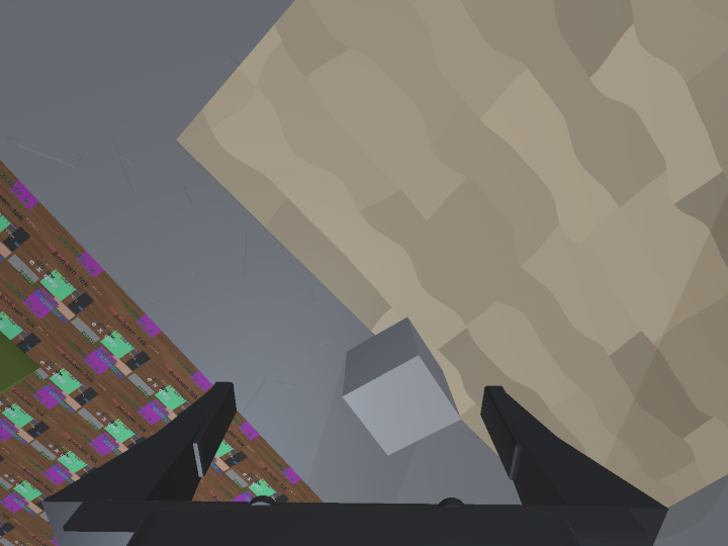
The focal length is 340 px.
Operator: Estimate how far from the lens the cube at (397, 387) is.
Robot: 17.1 cm
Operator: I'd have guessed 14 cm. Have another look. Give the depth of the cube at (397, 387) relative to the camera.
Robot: 17.1 cm
